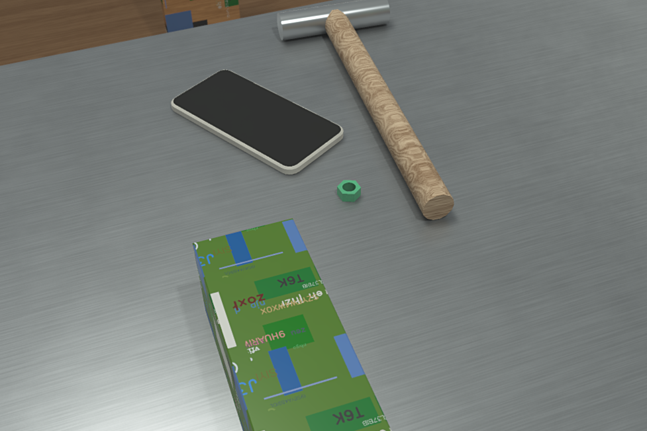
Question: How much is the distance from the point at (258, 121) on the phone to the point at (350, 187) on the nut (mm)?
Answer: about 112 millimeters

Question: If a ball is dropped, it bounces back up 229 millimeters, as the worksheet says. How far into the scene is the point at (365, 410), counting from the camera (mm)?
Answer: about 386 millimeters

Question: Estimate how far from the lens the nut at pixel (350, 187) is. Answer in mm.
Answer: about 605 millimeters

